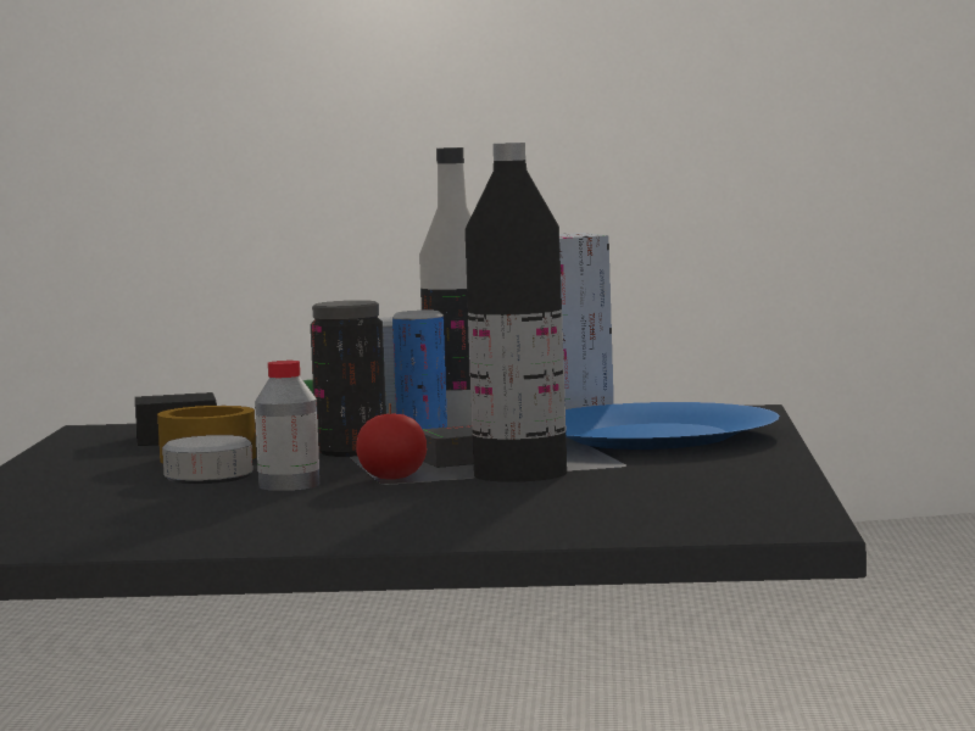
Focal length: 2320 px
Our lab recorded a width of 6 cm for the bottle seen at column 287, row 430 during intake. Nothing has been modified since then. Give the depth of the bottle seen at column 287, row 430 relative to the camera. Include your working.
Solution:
Real size = 6.0 cm, as given
Endpoints: (257, 426), (316, 424)
Size in pixels = sqrt((316 - 257)^2 + (426 - 424)^2) = 59 px
Distance from the camera = focal length * real size / size in pixels = 2320 * 6.0 / 59 = 235.9 cm
